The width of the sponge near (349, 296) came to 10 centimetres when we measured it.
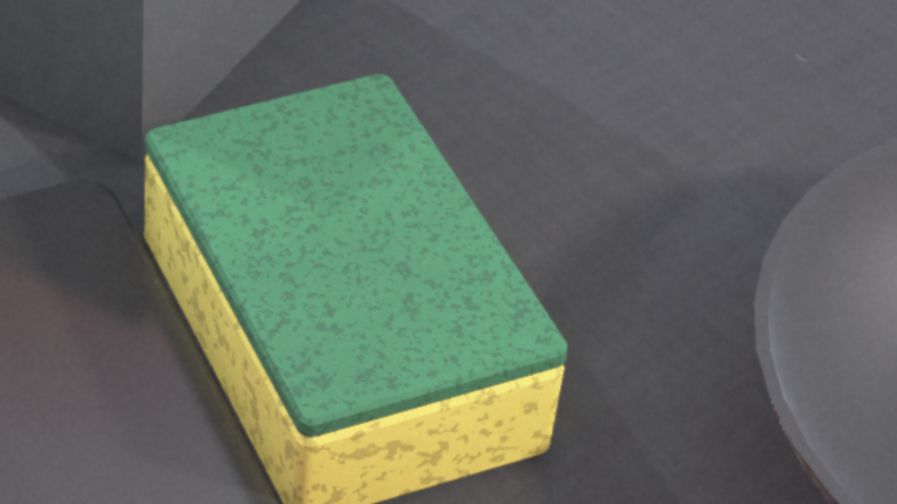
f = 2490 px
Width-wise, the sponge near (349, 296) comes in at 10 centimetres.
